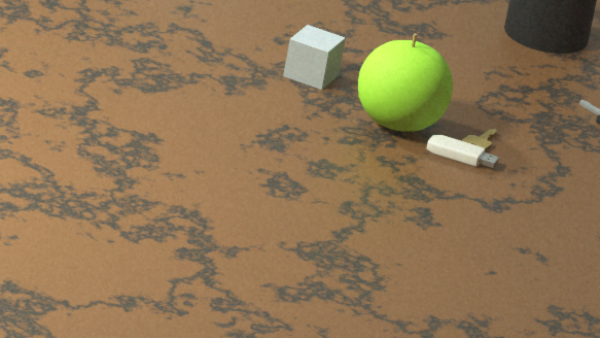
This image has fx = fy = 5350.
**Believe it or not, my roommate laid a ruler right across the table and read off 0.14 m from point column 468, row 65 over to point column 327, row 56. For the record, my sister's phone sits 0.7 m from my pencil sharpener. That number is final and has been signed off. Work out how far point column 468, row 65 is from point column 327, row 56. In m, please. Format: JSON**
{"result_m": 0.14}

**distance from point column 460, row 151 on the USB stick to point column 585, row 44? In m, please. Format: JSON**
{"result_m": 0.25}

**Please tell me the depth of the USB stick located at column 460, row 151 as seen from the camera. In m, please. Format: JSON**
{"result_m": 3.85}

